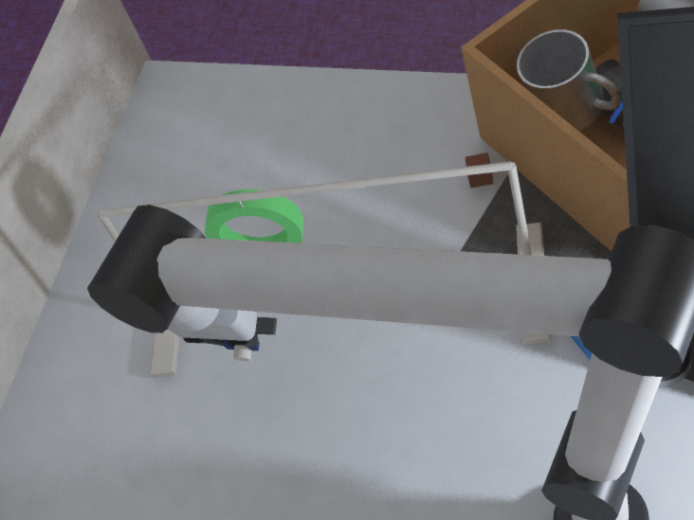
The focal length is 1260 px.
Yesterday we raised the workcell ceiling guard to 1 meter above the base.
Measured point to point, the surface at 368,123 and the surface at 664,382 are 0.5 meters apart.
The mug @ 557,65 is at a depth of 1.5 meters.
